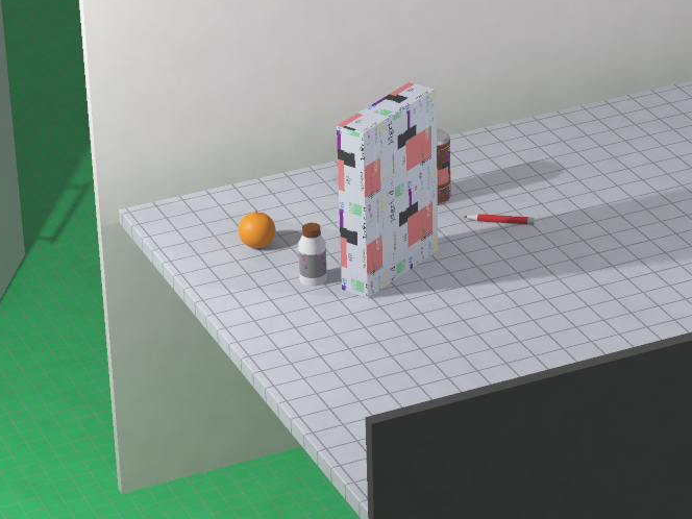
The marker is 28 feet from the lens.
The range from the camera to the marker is 28 feet.
